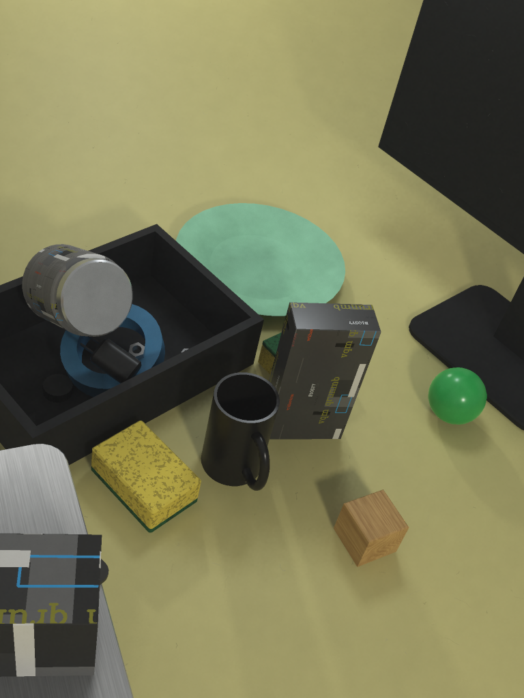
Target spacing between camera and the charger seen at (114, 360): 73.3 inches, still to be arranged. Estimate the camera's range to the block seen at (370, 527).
Maybe 33.2 inches.
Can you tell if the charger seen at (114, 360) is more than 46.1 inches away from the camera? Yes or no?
No.
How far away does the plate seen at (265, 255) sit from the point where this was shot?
Somewhere near 46.4 inches.
